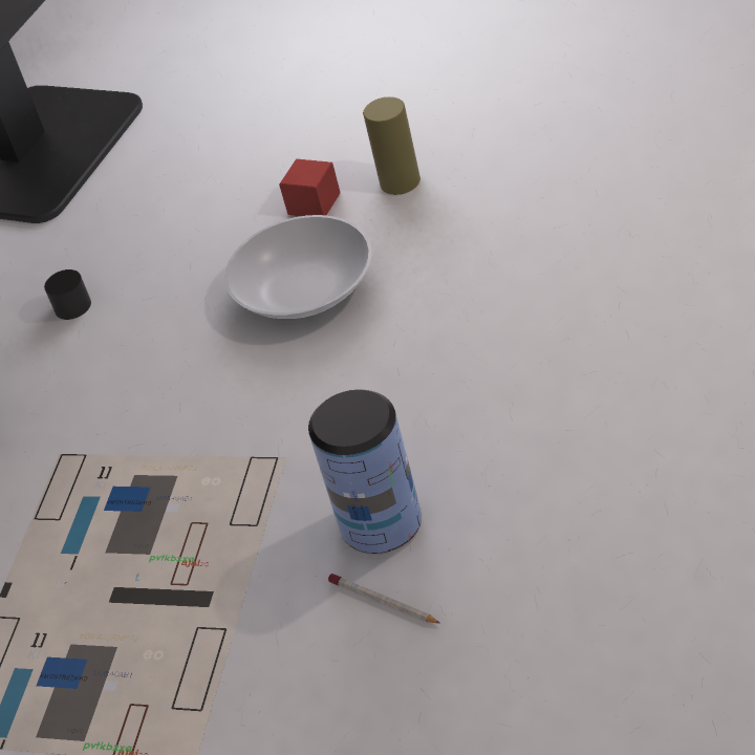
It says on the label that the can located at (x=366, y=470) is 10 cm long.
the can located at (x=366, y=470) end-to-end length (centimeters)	10
